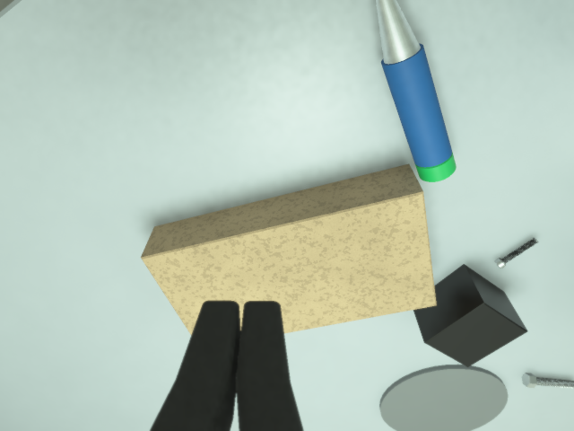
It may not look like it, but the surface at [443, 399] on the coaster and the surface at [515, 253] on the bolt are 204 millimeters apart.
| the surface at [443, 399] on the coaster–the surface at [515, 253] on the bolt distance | 204 millimeters |
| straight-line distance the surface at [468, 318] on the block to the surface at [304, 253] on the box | 138 millimeters |
